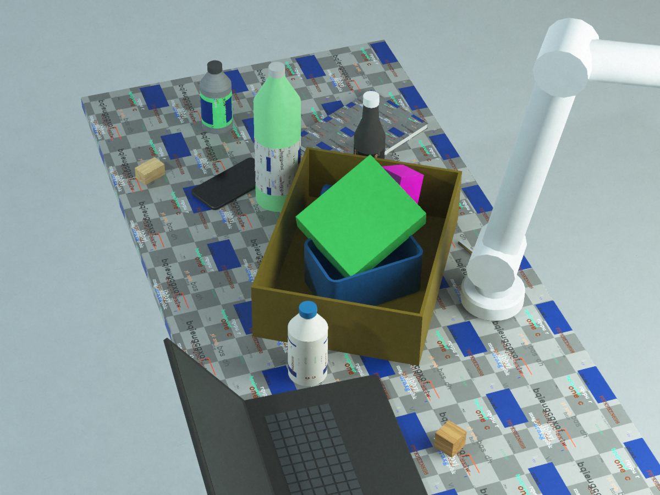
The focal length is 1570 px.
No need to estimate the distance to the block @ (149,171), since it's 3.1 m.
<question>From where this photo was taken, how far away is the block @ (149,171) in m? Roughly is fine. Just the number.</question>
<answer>3.1</answer>
